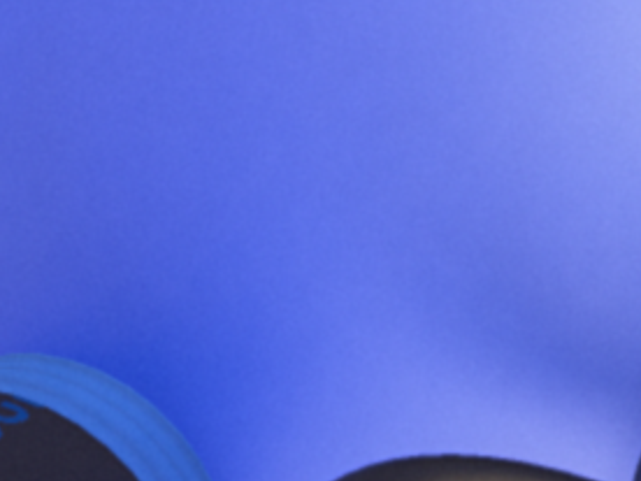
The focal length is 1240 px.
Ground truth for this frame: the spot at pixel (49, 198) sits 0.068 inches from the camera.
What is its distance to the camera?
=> That 0.068 inches doesn't fit this picture. I'd estimate 7.5 inches.
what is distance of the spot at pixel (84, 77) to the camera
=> 7.2 inches.
